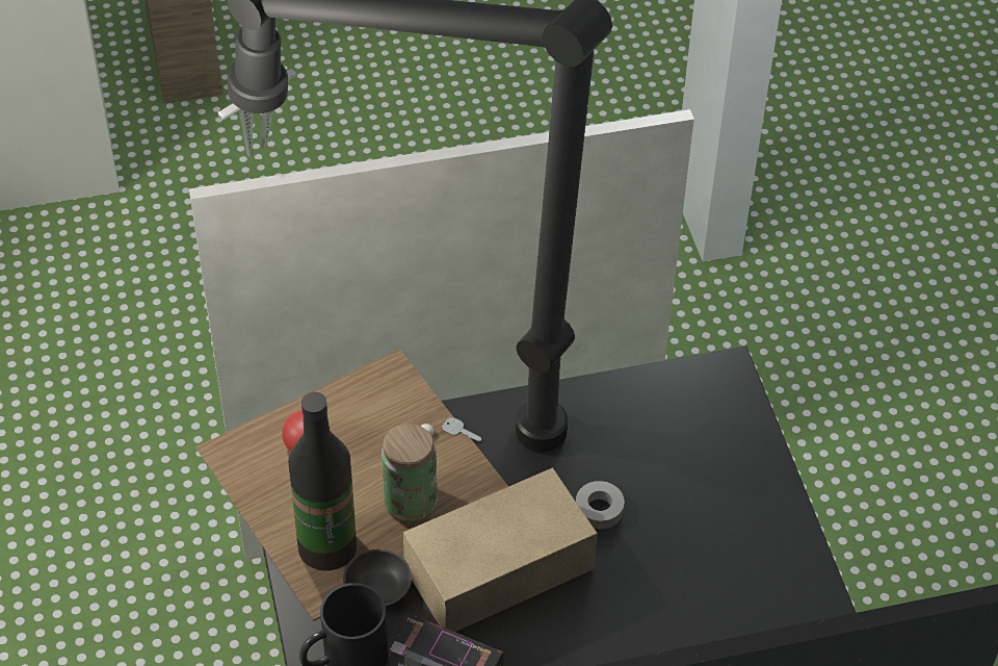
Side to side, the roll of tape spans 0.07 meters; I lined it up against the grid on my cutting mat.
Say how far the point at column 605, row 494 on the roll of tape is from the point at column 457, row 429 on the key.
The straight-line distance between the point at column 605, row 494 on the roll of tape and the point at column 457, row 429 on the key is 0.28 meters.
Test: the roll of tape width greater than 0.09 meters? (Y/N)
N
